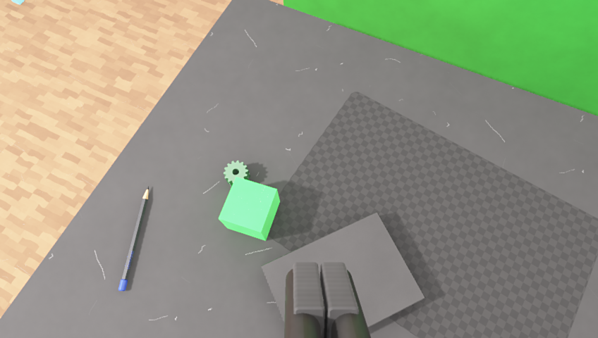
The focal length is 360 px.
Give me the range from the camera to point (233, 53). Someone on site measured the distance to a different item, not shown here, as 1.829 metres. 0.538 metres.
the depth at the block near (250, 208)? 0.398 metres.
